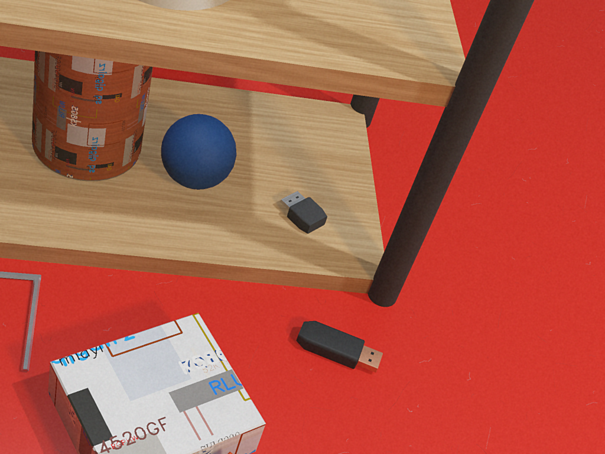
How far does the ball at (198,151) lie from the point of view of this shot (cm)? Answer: 59.1 cm
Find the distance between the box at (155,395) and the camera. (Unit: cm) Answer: 50.1 cm
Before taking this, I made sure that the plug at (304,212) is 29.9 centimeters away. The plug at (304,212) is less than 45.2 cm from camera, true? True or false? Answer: true
